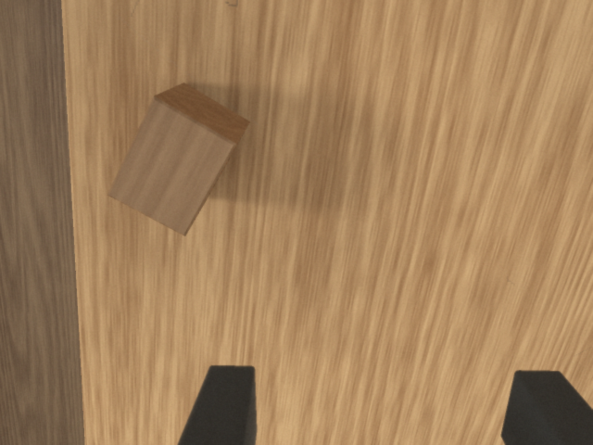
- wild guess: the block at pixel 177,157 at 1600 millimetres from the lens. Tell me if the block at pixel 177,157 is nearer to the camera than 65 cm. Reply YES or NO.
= YES
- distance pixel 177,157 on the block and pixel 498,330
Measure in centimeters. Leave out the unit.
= 13.2
